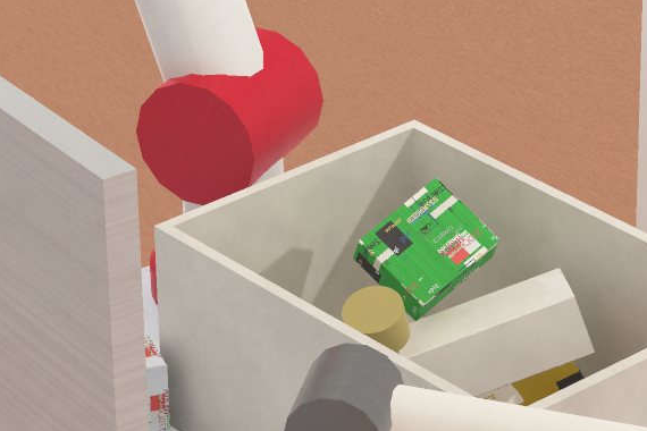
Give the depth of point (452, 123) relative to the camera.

Point (452, 123) sits 4.94m from the camera.

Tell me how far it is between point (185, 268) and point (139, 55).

Point (185, 268) and point (139, 55) are 2.75m apart.

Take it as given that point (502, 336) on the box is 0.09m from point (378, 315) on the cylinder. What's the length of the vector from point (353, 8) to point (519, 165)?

Going straight from point (353, 8) to point (519, 165) covers 0.6m.

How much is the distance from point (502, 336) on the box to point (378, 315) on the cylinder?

The direct distance between point (502, 336) on the box and point (378, 315) on the cylinder works out to 0.09m.

